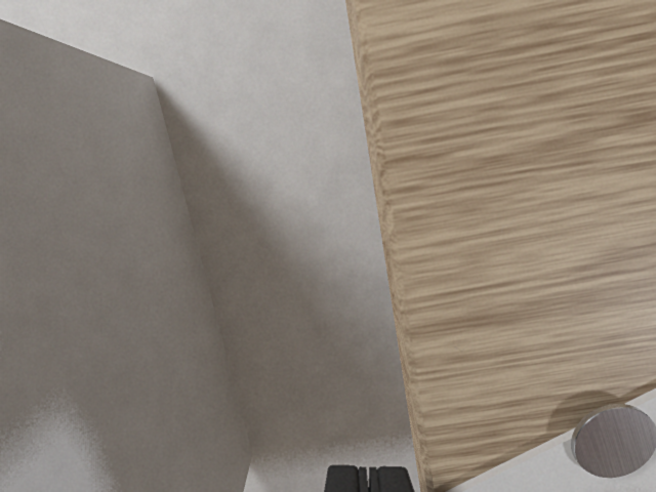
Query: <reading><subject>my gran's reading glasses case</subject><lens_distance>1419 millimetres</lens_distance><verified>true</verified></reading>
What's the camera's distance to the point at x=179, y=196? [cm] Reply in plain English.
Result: Roughly 76 cm.
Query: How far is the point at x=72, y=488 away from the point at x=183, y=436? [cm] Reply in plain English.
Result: Somewhere around 24.3 cm.
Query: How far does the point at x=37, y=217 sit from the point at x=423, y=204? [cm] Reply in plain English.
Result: Around 41.7 cm, point to point.
